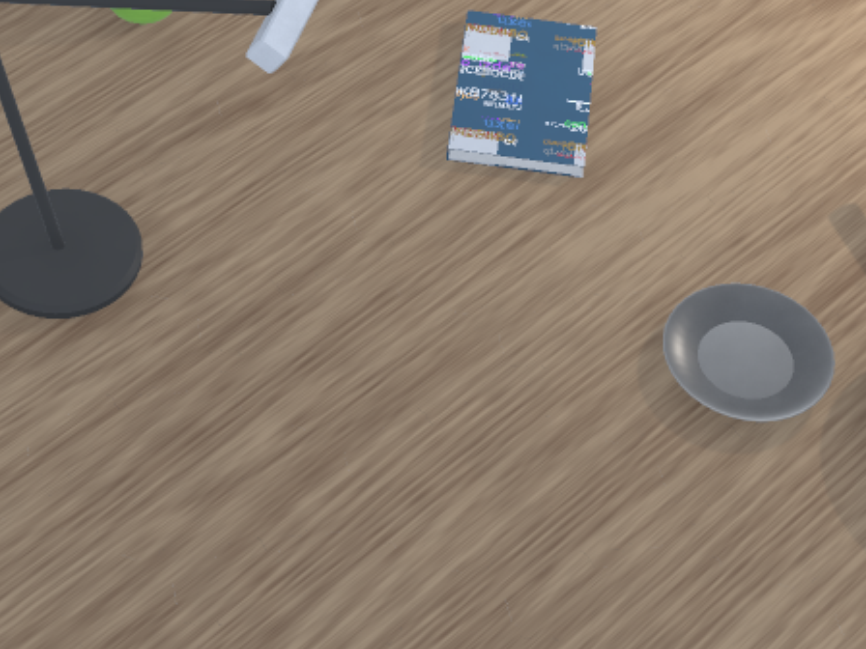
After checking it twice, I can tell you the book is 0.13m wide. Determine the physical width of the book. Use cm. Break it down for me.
Actual span = 13.0 cm (from the question)
There's nothing to calculate: the width is 13.0 cm.
